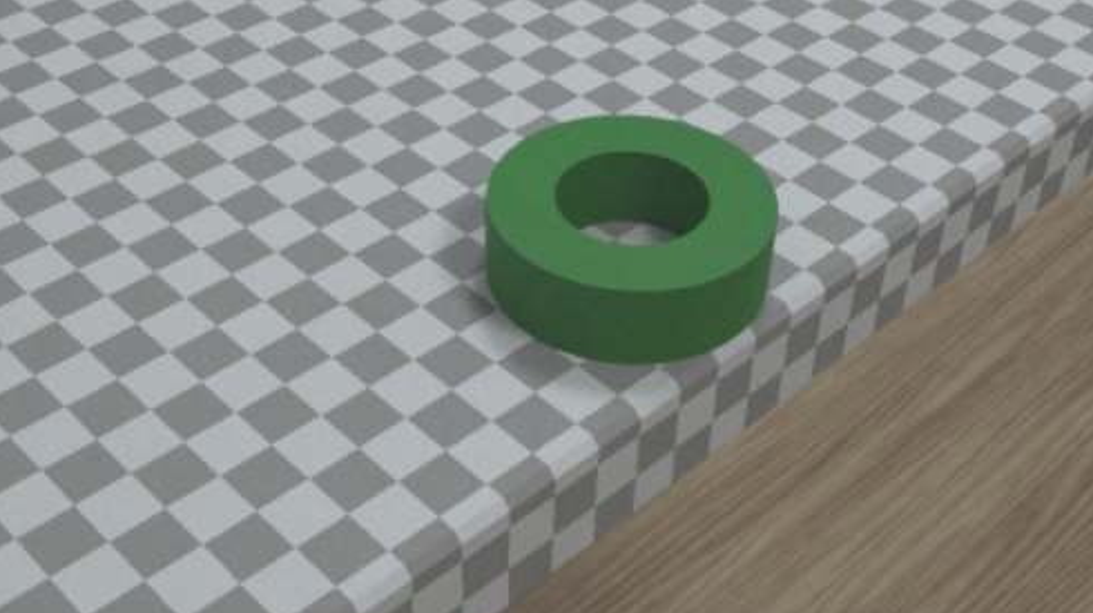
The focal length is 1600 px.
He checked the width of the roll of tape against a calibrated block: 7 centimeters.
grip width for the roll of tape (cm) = 7
